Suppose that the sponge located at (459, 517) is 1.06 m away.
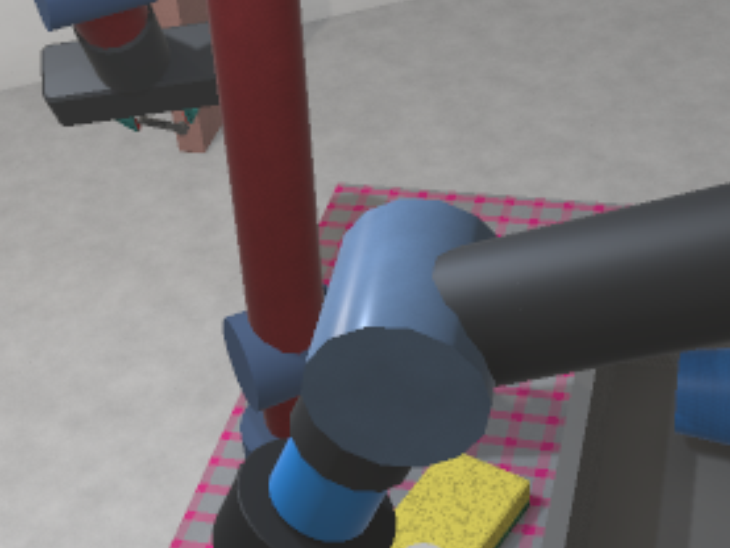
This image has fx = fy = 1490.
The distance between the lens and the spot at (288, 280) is 1.01 m.
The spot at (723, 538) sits 1.05 m from the camera.
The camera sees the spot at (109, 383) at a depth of 2.37 m.
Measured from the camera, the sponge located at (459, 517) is 1.06 m away.
